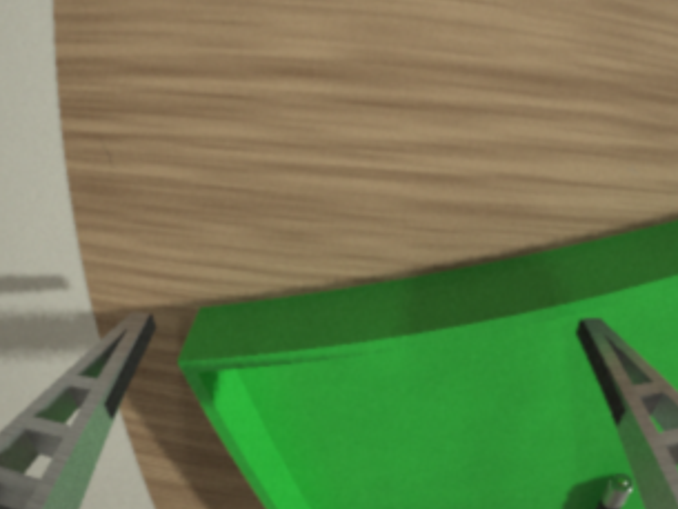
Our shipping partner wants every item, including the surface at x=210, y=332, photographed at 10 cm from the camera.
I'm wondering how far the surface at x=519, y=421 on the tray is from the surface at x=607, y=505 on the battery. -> Just about 7.5 cm.
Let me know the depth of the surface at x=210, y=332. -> 13.4 cm or so.
